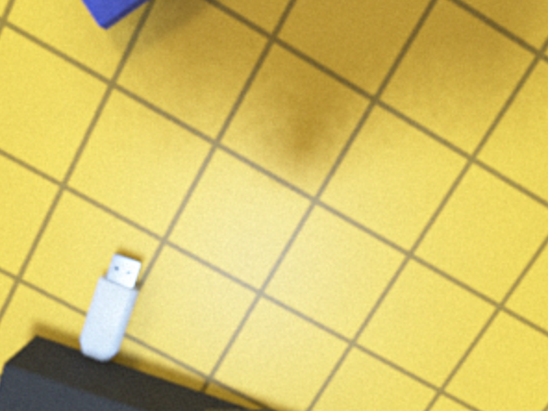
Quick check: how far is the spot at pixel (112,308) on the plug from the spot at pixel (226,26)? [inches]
5 inches
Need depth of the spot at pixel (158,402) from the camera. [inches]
9 inches
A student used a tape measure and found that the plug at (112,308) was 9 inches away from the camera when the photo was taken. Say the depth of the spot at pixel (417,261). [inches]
9 inches
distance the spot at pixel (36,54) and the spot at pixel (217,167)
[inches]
3 inches
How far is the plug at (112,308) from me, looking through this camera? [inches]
9 inches
